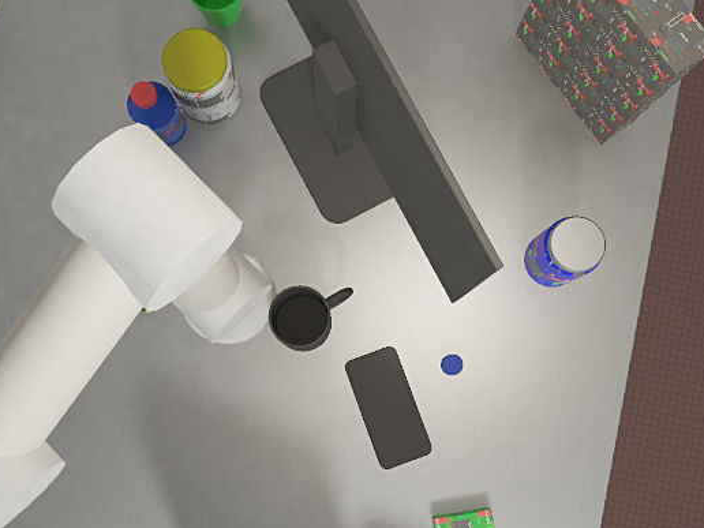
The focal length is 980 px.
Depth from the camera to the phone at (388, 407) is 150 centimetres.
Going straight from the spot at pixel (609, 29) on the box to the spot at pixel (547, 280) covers 38 centimetres.
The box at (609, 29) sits 129.2 centimetres from the camera.
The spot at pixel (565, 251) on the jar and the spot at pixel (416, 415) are 34.3 centimetres apart.
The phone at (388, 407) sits 150 centimetres from the camera.
